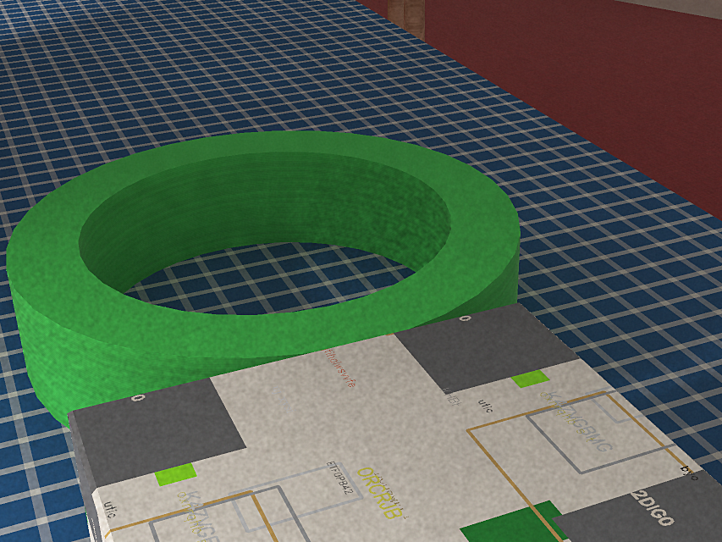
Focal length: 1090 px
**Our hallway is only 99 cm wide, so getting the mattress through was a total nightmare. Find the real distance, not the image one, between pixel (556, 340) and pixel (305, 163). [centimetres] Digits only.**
10.2

